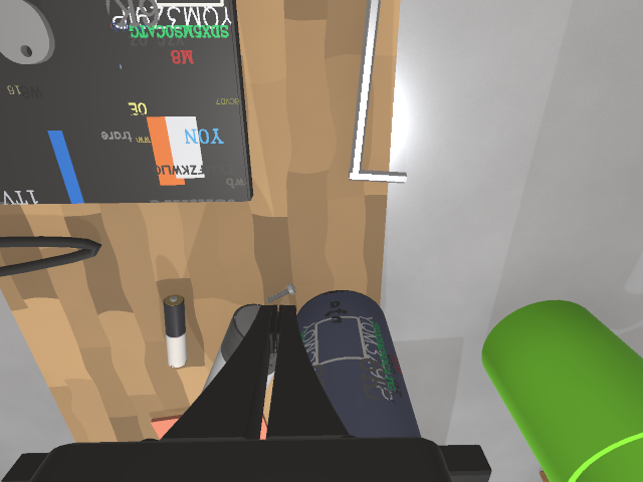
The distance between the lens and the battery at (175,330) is 193 mm.
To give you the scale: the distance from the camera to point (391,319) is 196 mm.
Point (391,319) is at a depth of 196 mm.
